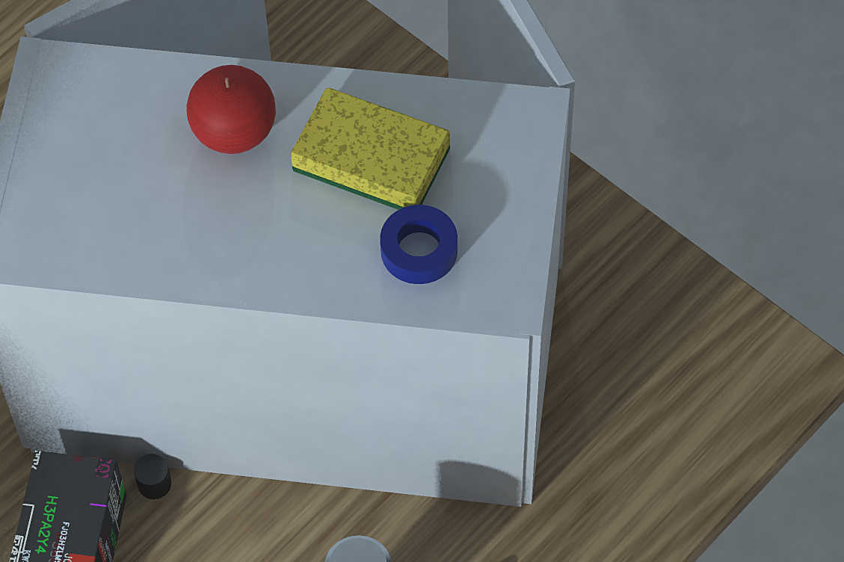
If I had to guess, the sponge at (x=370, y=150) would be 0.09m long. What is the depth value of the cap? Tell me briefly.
I'd say 2.12m.
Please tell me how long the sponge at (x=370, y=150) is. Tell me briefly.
About 0.11m.
